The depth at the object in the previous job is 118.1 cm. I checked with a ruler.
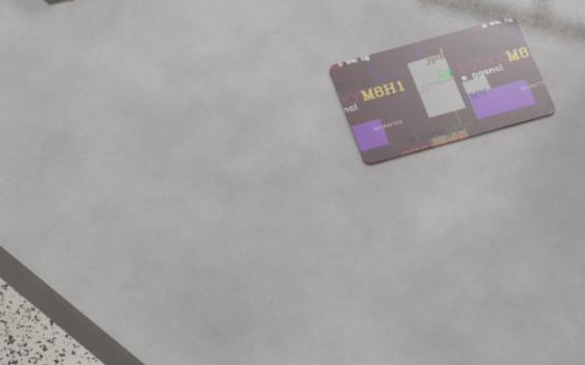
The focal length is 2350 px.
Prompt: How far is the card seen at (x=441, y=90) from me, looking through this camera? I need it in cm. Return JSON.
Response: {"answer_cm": 100.7}

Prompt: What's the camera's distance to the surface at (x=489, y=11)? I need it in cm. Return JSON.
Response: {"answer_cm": 103}

